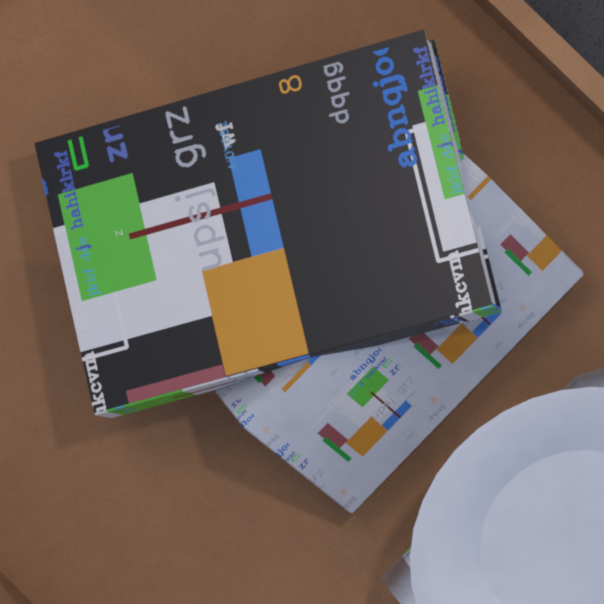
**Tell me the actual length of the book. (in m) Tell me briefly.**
It measures roughly 0.2 m.

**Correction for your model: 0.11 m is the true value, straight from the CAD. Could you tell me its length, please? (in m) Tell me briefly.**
It's 0.11 m long.

